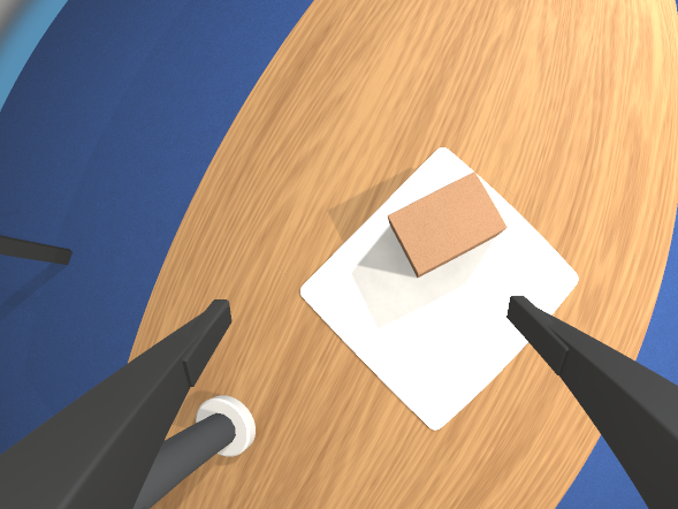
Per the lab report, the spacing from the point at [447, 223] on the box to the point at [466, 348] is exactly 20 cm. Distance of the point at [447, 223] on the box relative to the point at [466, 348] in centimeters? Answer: 20
